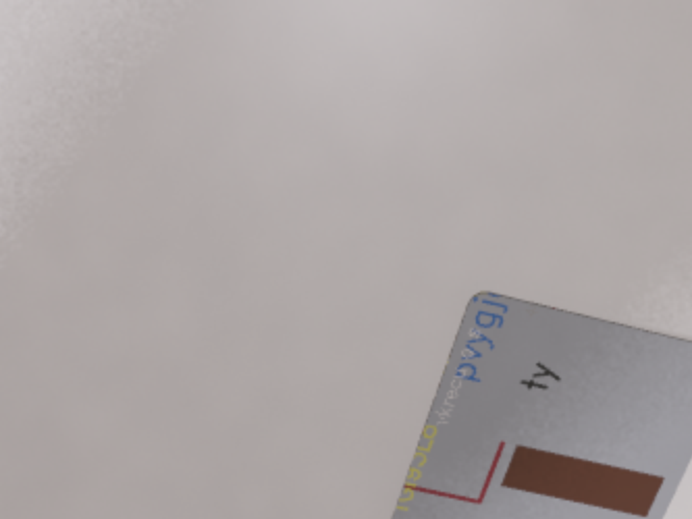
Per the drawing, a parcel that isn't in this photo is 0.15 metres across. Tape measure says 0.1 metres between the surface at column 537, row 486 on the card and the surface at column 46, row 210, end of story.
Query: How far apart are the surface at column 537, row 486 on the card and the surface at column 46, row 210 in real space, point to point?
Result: 0.1 metres
